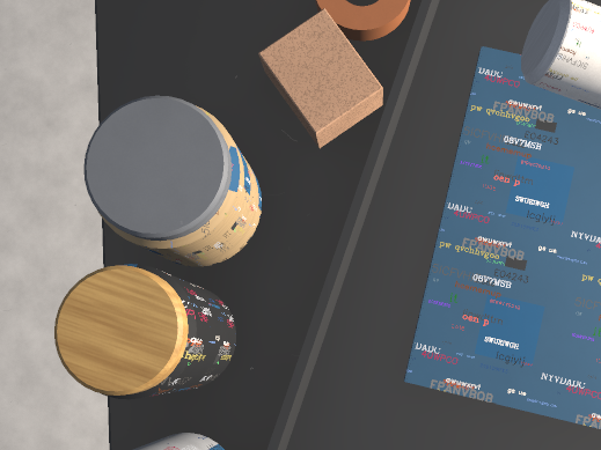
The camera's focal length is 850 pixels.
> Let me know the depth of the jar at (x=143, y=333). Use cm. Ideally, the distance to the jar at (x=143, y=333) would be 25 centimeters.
40.2 cm
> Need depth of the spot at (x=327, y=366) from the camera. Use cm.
53.6 cm
